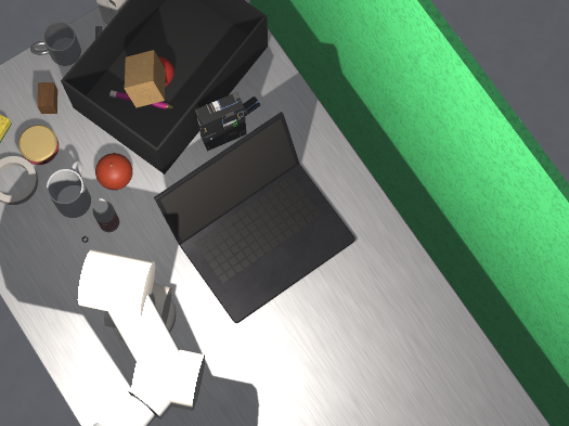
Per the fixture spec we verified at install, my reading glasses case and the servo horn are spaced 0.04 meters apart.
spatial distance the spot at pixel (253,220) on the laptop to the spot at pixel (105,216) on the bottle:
0.32 meters
